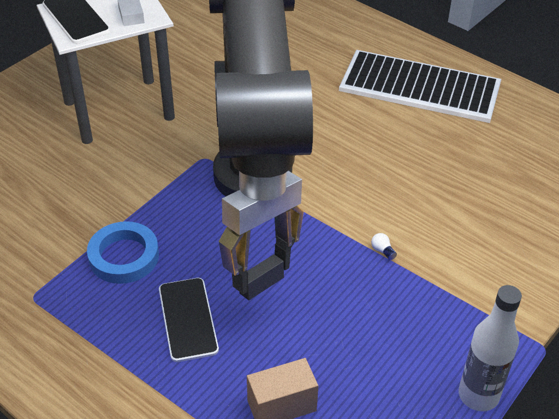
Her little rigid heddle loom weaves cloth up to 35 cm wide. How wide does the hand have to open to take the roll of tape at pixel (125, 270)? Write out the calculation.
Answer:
Distance from the camera: about 145.9 cm
Edge pixels: (88, 258), (158, 246)
Span in pixels = sqrt((158 - 88)^2 + (258 - 246)^2) = 71 px
Focal length: about 900 px
Real span = distance from the camera * span in pixels / focal length = 145.9 * 71 / 900 = 11.5 cm
